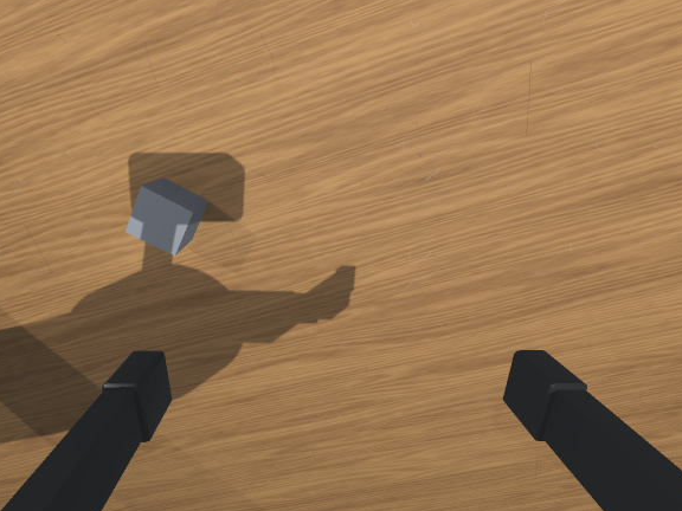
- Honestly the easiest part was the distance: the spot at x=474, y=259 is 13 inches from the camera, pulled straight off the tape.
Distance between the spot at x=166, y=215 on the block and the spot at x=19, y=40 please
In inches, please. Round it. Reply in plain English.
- It comes to 7 inches.
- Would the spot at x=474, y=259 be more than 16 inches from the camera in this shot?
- no
